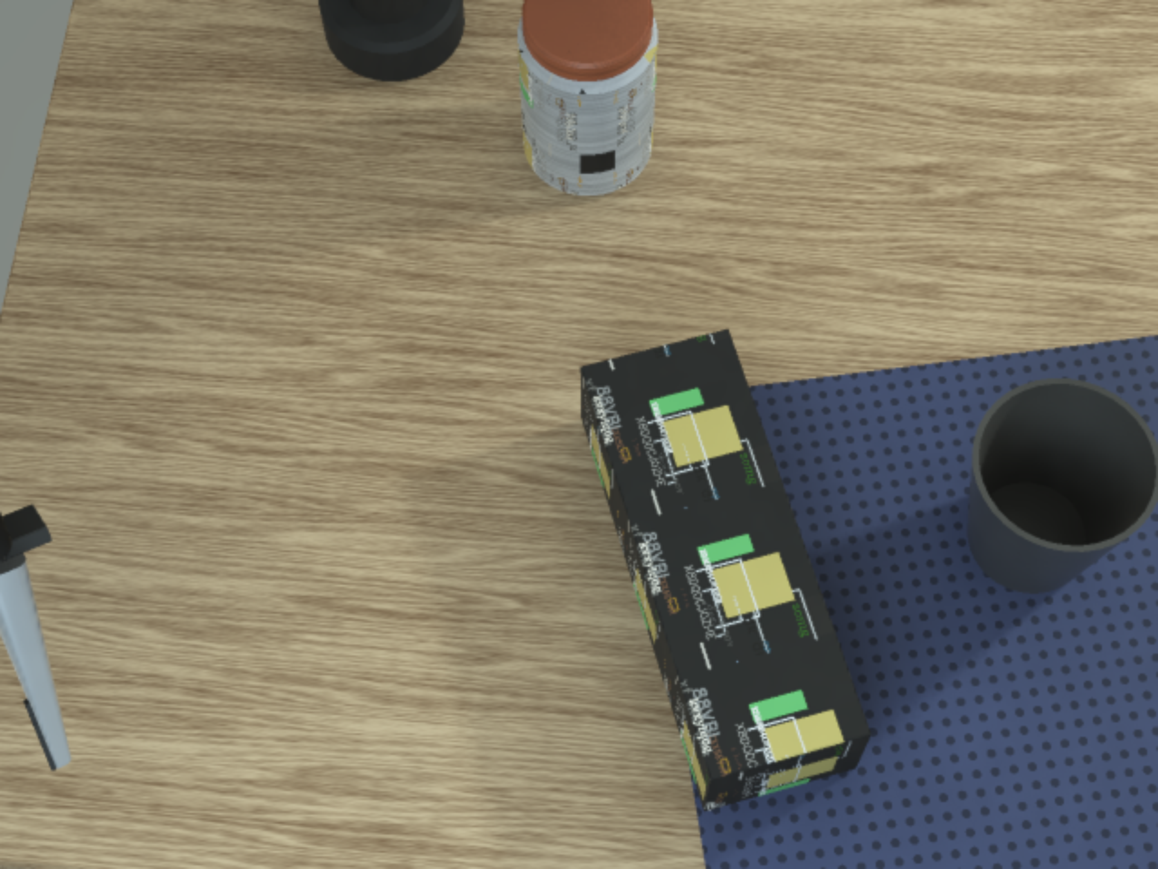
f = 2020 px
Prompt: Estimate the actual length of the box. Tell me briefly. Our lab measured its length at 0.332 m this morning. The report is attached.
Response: Based on your figure, 0.332 m.

